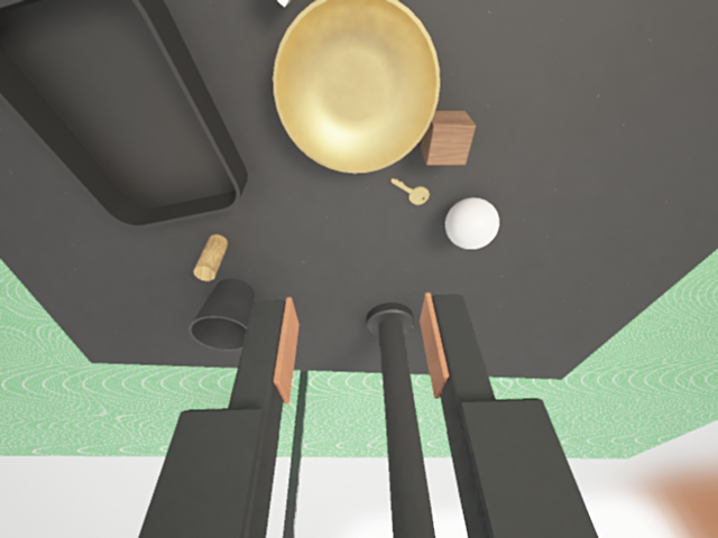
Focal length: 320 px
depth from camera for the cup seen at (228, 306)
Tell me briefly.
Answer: The distance from the camera to the cup seen at (228, 306) is 480 millimeters.
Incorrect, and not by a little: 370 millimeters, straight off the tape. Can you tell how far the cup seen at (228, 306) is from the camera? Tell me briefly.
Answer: The cup seen at (228, 306) is at a depth of 370 millimeters.
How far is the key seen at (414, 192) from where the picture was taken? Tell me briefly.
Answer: Measured from the camera, the key seen at (414, 192) is 327 millimeters away.
